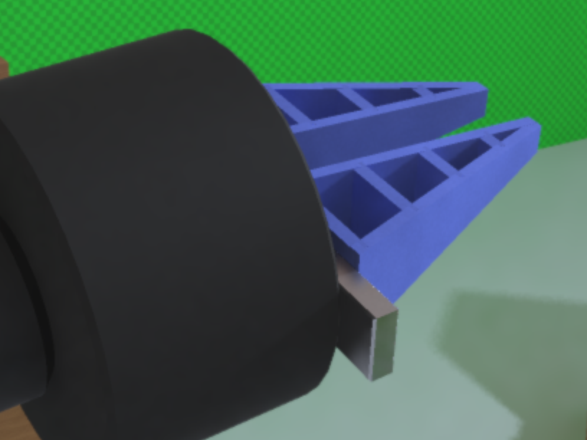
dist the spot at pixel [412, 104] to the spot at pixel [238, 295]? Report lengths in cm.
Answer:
9
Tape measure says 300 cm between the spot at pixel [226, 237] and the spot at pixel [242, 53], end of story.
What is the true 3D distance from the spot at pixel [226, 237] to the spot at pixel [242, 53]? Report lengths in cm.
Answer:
300
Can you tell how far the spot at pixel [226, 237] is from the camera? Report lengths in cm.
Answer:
23
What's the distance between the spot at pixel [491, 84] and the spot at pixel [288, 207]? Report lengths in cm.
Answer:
347
